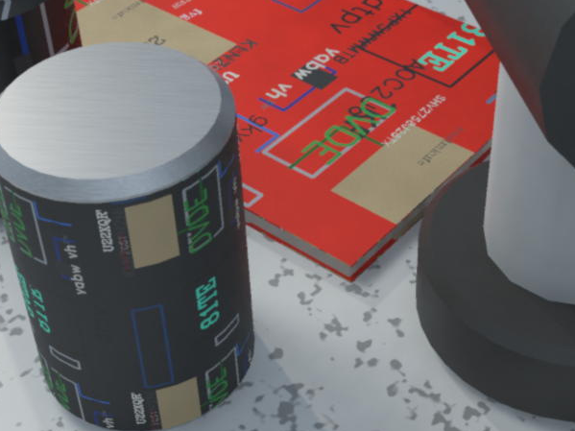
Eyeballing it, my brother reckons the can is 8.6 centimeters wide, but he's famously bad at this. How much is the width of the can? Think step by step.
Distance from the camera: about 34.6 cm
Opposite edges: (16, 267), (243, 206)
Apparent span = sqrt((243 - 16)^2 + (267 - 206)^2) = 235 px
Focal length: about 1150 px
Physical span = distance from the camera * apparent span / focal length = 34.6 * 235 / 1150 = 7.1 cm
